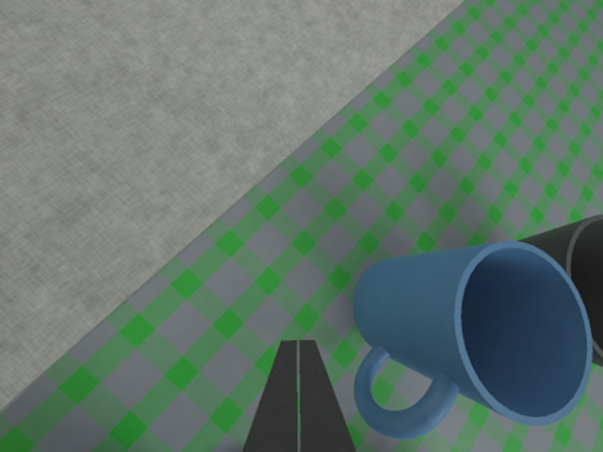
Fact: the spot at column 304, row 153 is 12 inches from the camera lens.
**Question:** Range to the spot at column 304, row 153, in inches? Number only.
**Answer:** 12

